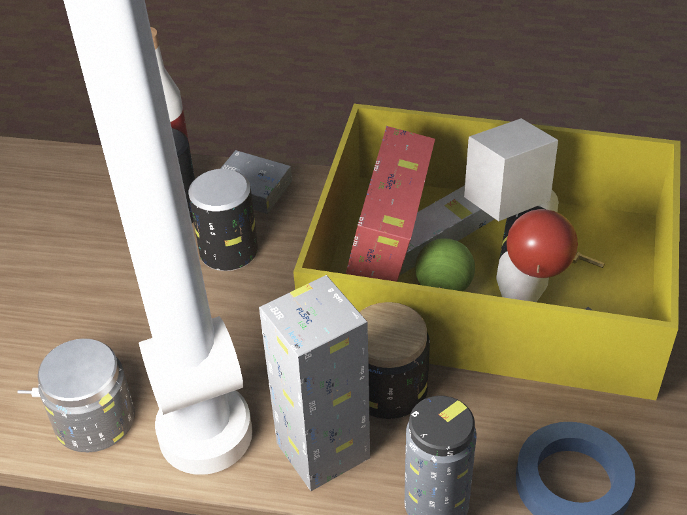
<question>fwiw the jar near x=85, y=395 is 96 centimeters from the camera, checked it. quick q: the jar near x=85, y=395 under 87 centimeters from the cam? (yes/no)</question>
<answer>no</answer>
